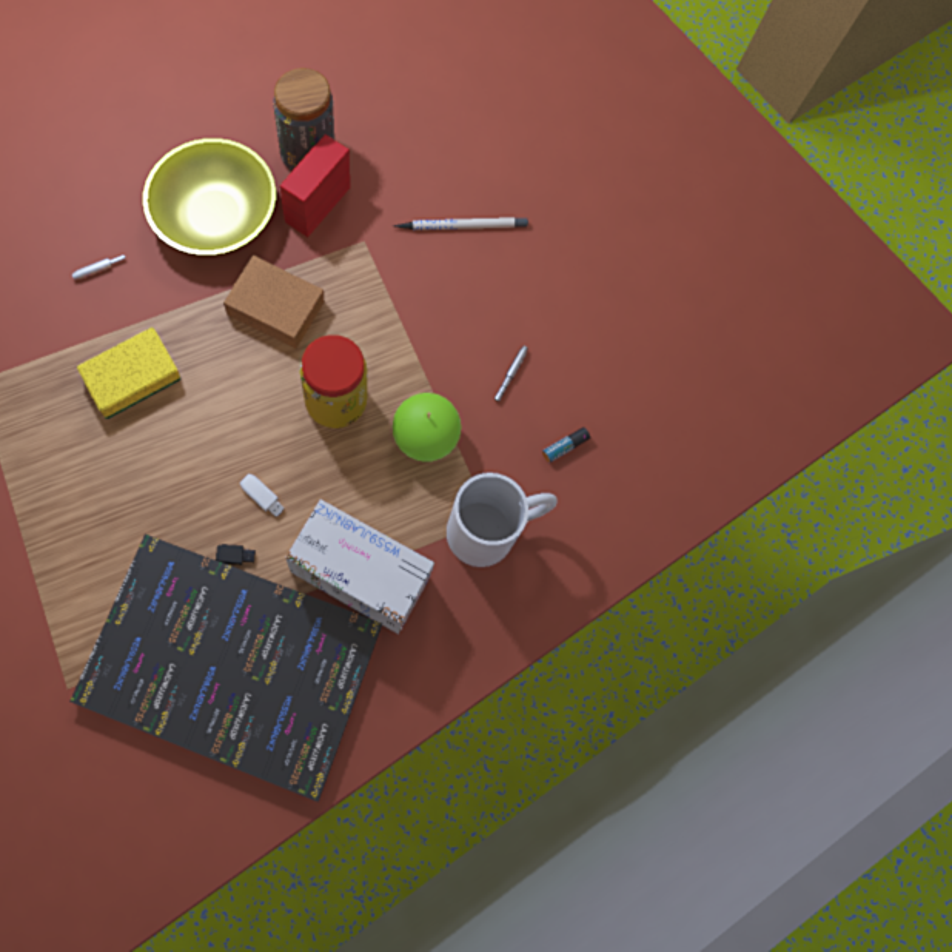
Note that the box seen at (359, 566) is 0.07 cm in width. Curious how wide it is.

0.07 cm can't be right. It looks like about 0.07 m.

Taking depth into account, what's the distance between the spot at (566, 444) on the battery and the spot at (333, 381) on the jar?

0.252 m

